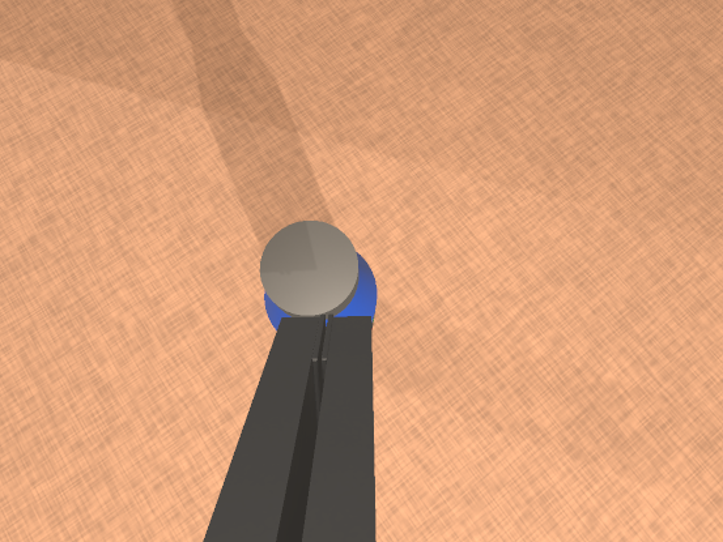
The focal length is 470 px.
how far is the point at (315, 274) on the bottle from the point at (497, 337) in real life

Straight line: 6.4 in.

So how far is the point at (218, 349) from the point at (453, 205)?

My estimate is 6.5 in.

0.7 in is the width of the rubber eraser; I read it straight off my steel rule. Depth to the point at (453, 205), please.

That's 11.5 in.

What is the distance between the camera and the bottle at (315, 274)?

Looks like 5.6 in.

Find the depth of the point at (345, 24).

Looks like 12.9 in.

